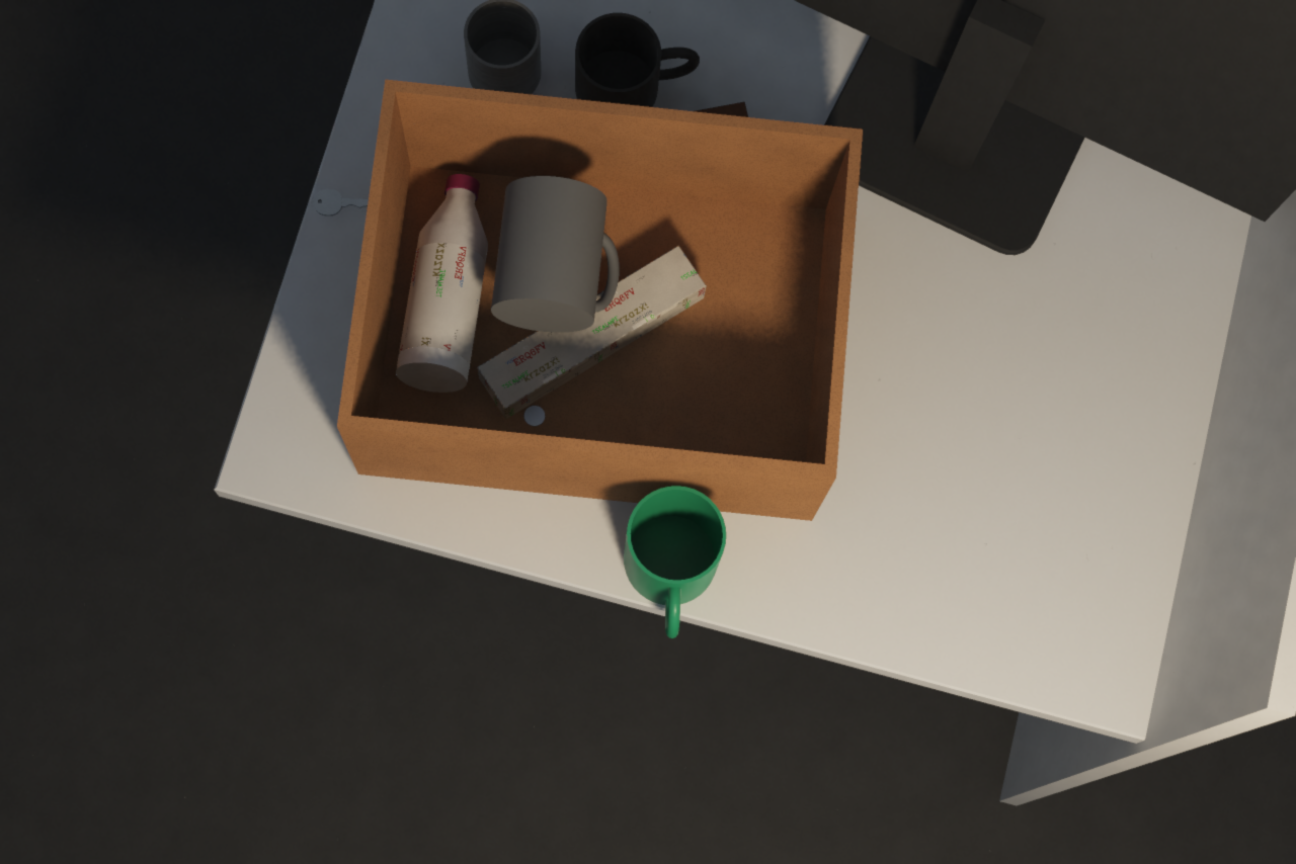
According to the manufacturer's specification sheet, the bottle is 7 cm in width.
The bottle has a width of 7 cm.
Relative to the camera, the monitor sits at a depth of 195 cm.
